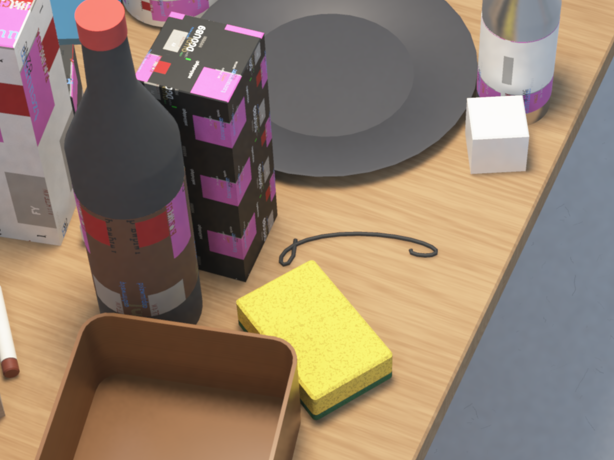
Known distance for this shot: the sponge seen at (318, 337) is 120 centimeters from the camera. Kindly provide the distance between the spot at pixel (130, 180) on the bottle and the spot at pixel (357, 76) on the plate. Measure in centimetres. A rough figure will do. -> About 35 centimeters
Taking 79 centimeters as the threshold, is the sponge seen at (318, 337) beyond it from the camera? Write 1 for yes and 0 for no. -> 1
